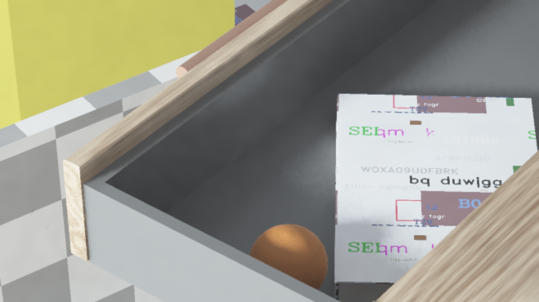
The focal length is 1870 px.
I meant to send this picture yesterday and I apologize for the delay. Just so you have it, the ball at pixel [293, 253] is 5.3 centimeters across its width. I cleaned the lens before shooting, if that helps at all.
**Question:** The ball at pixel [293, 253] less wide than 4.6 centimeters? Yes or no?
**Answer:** no

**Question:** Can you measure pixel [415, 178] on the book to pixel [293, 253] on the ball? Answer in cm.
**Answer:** 16.1 centimeters

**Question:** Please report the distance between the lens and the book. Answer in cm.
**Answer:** 147.7 centimeters

